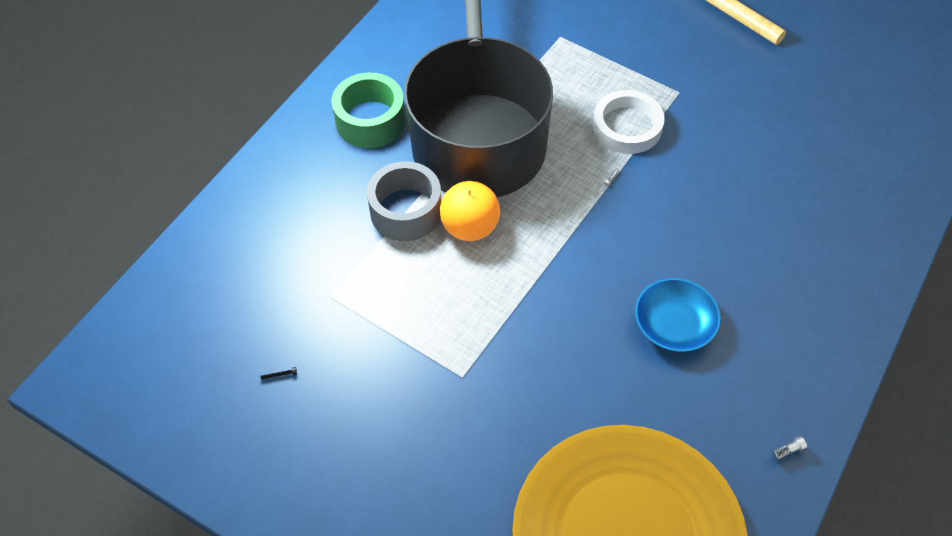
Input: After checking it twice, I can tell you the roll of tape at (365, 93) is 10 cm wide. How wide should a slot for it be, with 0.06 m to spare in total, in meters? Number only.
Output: 0.16
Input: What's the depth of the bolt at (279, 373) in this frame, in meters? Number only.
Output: 1.28
